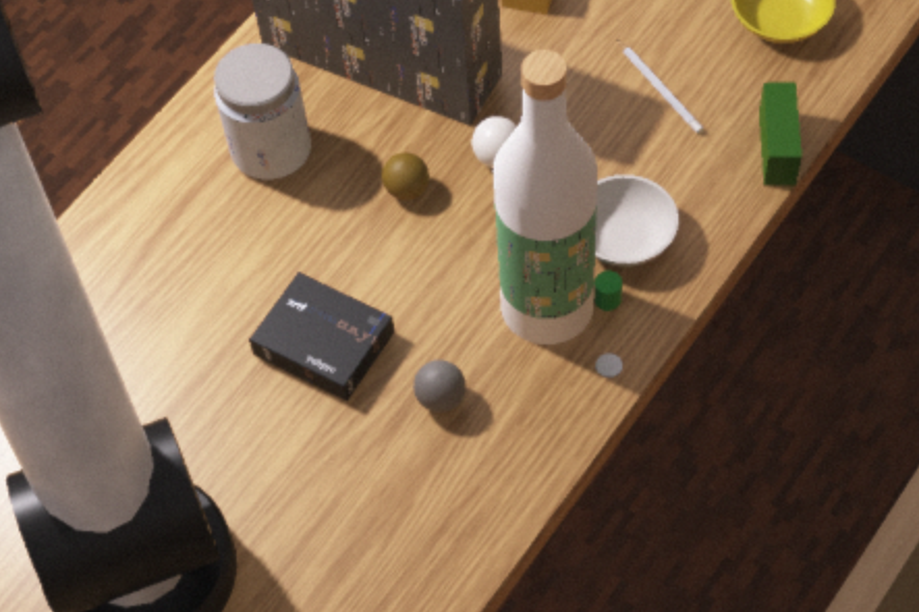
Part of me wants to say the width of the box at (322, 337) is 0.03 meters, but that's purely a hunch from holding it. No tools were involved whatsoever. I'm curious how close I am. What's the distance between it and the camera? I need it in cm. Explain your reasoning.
Real span ≈ 9.4 cm
Edge pixels: (271, 310), (371, 360)
Span in pixels = sqrt((371 - 271)^2 + (360 - 310)^2) = 112 px
Focal length ≈ 1800 px
Depth = focal length * real span / span in pixels = 1800 * 9.4 / 112 = 151.1 cm
